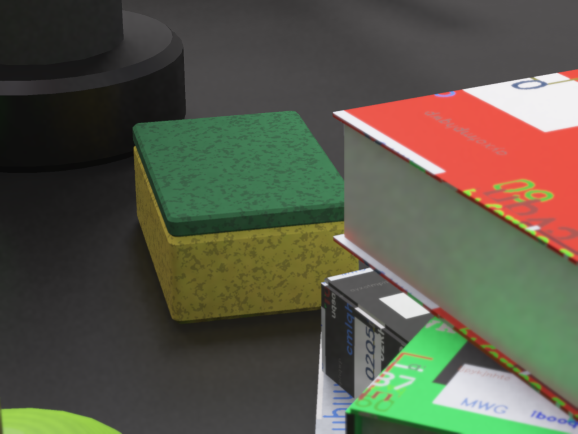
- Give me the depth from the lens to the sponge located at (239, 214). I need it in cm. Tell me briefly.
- Somewhere near 47.1 centimeters.
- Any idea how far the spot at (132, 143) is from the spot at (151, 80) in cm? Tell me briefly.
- Estimated: 2.4 centimeters.
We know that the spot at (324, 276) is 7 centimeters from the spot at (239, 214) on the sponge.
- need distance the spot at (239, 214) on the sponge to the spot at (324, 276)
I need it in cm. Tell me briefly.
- 7 centimeters, going by the figure you gave.
